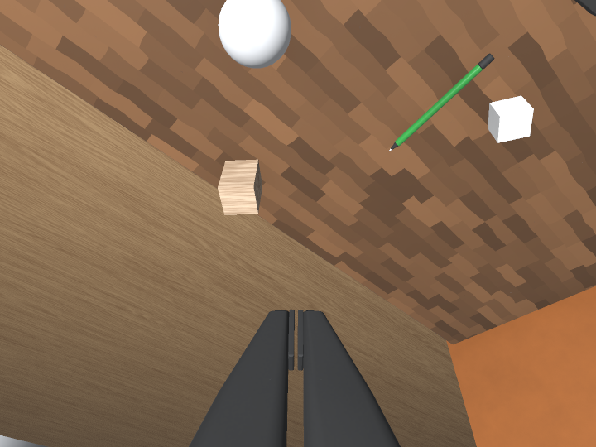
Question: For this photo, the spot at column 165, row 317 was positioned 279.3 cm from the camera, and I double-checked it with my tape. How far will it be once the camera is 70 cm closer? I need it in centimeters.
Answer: Going by the figure you gave, it's 209.3 cm.

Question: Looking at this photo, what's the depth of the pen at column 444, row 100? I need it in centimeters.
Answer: That's 57.1 cm.

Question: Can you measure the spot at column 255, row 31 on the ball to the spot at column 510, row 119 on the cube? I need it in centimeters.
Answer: 38 cm

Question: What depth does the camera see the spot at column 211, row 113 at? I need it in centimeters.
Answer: That's 60.6 cm.

